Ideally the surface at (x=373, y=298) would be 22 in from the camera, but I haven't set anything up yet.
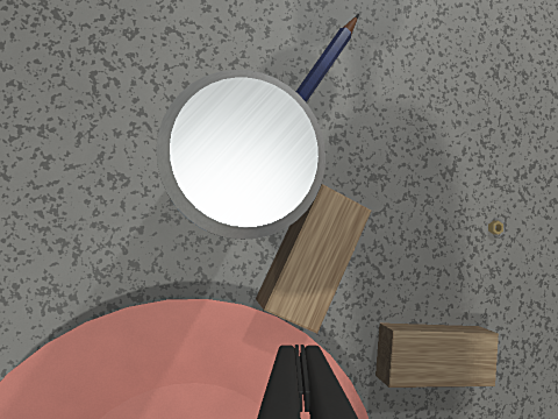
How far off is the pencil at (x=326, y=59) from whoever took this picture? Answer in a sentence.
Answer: The camera is 9.7 in from the pencil at (x=326, y=59).
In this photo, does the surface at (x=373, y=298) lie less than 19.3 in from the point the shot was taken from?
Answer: Yes
